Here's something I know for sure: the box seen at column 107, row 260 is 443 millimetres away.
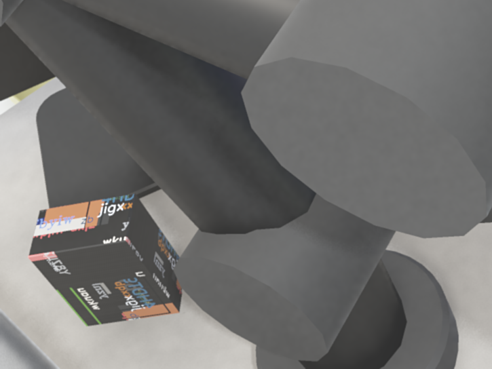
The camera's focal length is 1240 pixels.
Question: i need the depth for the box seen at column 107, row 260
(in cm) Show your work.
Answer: Distance = 44.3 cm (from the question)
No estimate is needed, so the answer is 44.3 cm.
